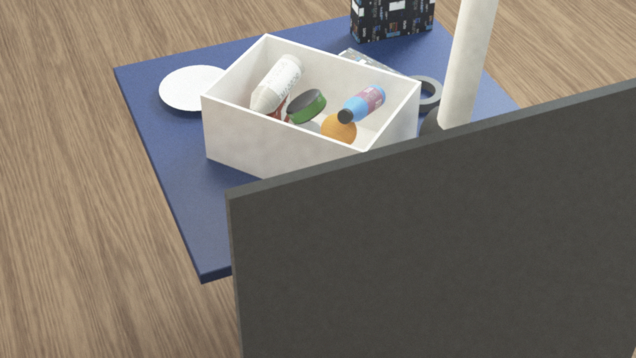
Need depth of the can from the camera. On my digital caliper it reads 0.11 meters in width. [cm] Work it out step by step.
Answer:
Actual size ≈ 11.0 cm, as given
Endpoints: (290, 117), (323, 95)
Size in the image = √((323 - 290)² + (117 - 95)²) = 40 px
Focal length ≈ 890 px
Depth = focal length · actual size / size in the image = 890 · 11.0 / 40 = 244.8 cm
